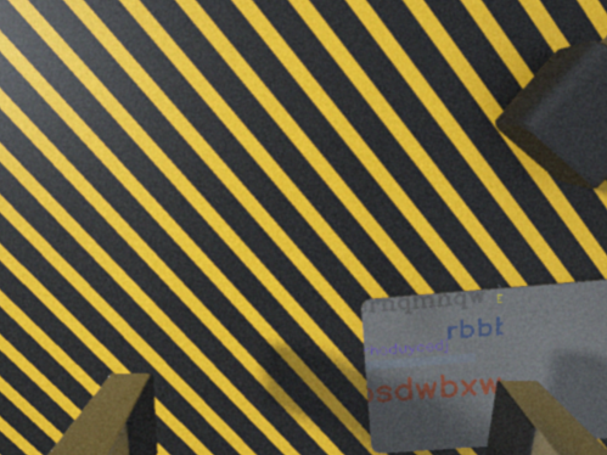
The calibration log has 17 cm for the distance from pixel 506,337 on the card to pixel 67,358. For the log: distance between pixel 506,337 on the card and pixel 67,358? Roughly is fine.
17 cm
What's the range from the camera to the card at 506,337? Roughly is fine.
17 cm
